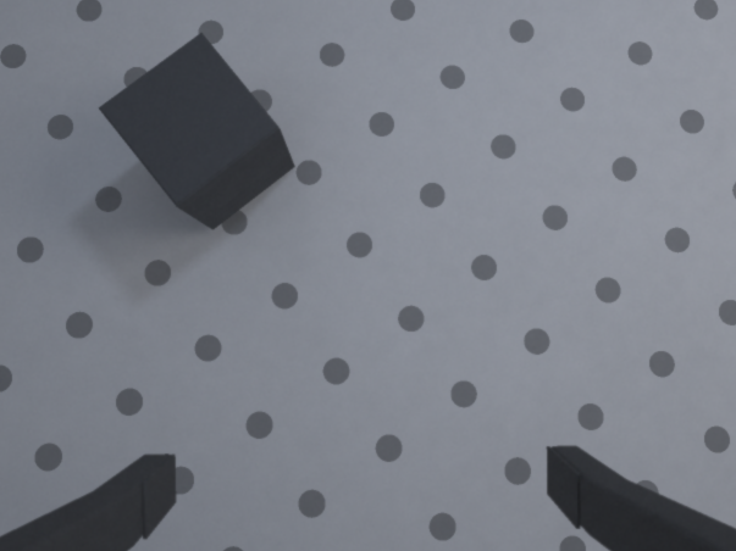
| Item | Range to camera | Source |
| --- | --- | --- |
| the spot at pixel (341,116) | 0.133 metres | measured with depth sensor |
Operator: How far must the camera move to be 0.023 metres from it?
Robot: 0.11 metres
